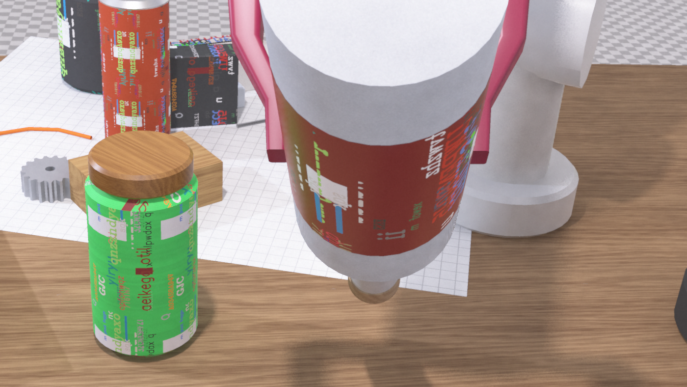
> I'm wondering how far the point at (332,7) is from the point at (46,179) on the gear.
Approximately 506mm
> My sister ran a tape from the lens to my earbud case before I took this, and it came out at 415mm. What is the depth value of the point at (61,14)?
Approximately 907mm
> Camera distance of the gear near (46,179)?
Approximately 759mm
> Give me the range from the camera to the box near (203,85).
Approximately 874mm
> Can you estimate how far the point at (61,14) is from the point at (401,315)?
Approximately 440mm
